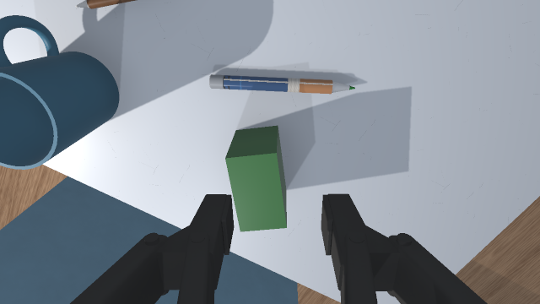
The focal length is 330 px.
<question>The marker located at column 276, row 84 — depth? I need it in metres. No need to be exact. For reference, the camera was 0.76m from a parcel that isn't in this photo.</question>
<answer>0.34m</answer>
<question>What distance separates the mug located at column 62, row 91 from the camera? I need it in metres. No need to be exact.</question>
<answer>0.28m</answer>
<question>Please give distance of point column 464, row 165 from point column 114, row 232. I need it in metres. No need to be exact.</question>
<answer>0.68m</answer>
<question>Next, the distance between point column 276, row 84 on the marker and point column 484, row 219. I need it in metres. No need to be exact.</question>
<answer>0.31m</answer>
